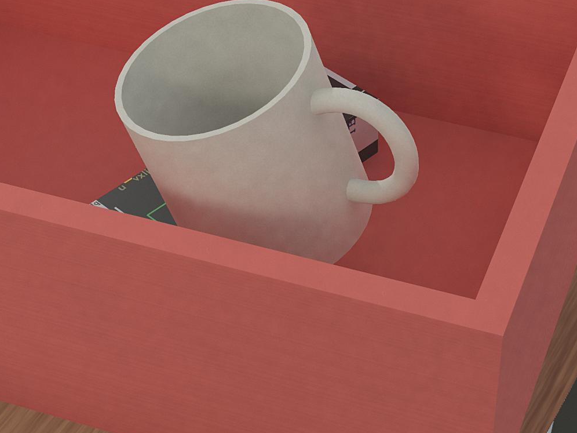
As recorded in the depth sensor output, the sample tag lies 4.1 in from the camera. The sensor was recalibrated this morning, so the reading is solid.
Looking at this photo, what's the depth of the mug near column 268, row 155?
24.8 in.
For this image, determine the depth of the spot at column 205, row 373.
25 in.
